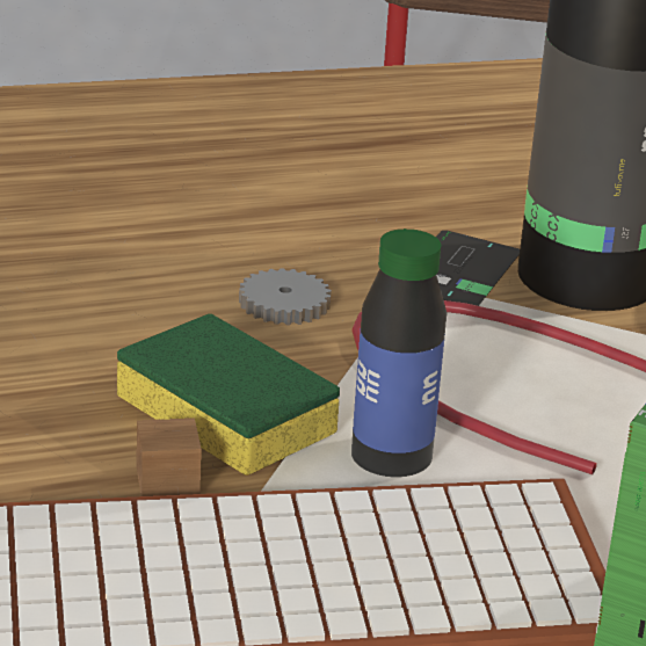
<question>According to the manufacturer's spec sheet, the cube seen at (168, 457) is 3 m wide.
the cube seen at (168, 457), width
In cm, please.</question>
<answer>It looks closer to 3 centimeters, so I'd double-check that 3 m.</answer>
